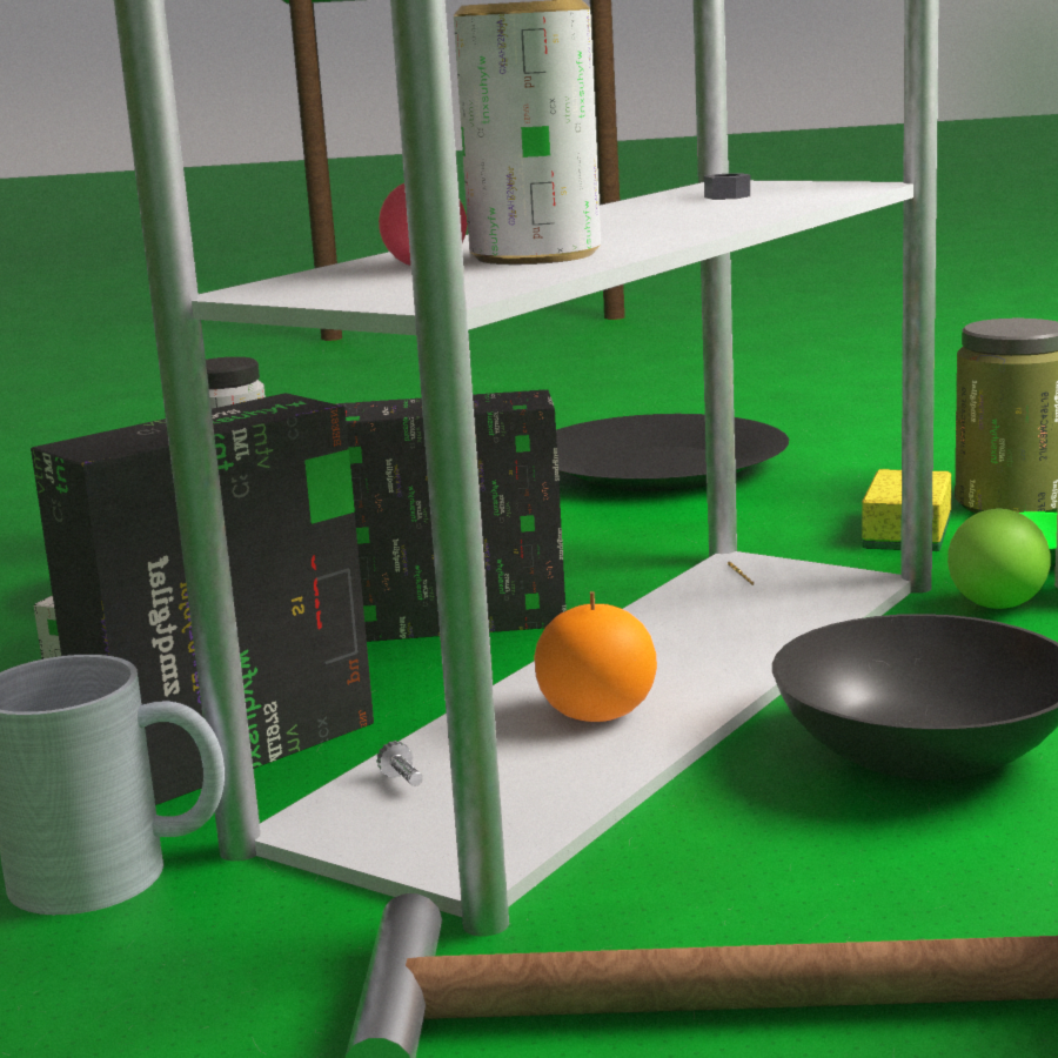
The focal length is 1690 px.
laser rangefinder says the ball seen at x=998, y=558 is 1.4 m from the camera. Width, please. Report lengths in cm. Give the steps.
Depth = 140.0 cm (from the question)
Edge pixels: (948, 558), (1050, 558)
Span in the image = 1050 - 948 = 102 px
True span = depth * span in the image / focal length = 140.0 * 102 / 1690 = 8.4 cm
